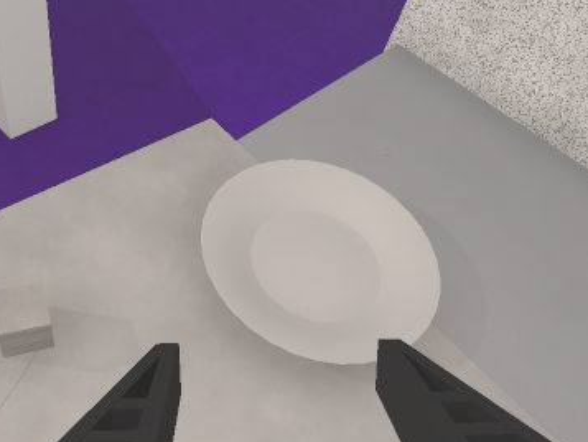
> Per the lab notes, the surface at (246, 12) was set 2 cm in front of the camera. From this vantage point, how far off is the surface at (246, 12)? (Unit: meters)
I think there's been a mix-up: it looks like 1.991 metres, not 2 cm.
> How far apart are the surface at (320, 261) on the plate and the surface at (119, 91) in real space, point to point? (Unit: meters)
I get 1.337 metres.
